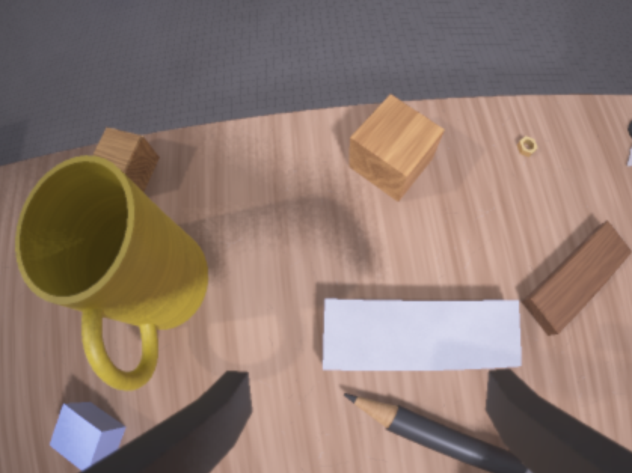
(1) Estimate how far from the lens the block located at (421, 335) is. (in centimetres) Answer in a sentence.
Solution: The block located at (421, 335) has a depth from the camera of 22.7cm.
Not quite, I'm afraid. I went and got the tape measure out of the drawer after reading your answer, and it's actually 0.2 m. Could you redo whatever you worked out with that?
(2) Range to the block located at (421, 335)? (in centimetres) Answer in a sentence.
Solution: The range from the camera to the block located at (421, 335) is 20cm.
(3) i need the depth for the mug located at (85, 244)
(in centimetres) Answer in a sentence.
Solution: The depth of the mug located at (85, 244) is 19.8cm.
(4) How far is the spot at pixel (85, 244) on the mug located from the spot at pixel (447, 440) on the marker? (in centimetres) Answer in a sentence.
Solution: The Euclidean distance from the spot at pixel (85, 244) on the mug to the spot at pixel (447, 440) on the marker measures 20.6cm.
